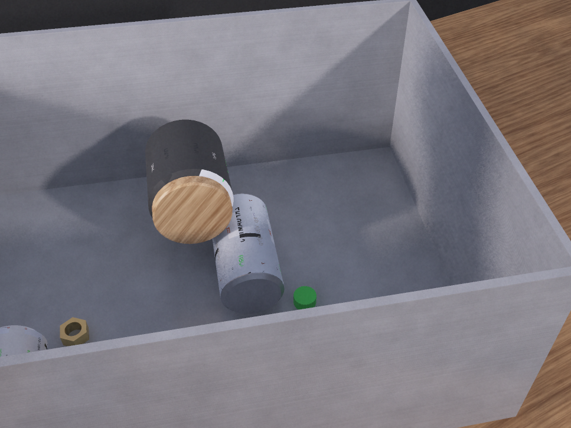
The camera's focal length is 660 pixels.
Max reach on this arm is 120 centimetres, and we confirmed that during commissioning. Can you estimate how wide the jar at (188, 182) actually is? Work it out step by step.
Distance ≈ 67.1 cm
Edges: (147, 184), (229, 179)
Size in the image = √((229 - 147)² + (184 - 179)²) = 82 px
Physical size = distance × size in the image / focal length = 67.1 × 82 / 660 = 8.3 cm
